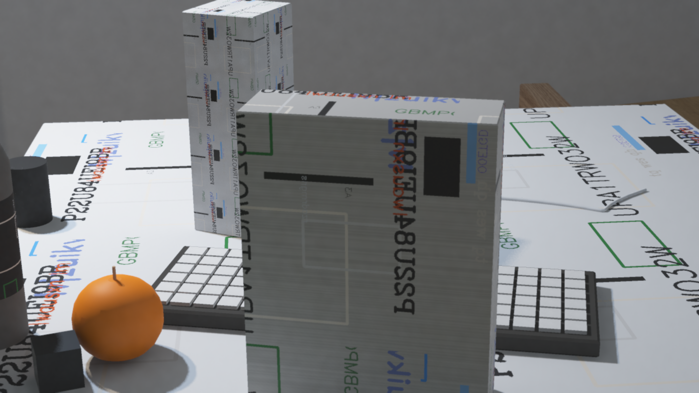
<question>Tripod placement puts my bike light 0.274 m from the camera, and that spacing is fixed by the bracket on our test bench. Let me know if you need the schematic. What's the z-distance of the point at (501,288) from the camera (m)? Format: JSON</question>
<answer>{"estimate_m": 0.906}</answer>
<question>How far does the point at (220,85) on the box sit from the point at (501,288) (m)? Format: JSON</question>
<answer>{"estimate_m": 0.312}</answer>
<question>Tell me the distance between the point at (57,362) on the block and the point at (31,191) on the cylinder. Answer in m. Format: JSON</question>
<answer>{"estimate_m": 0.331}</answer>
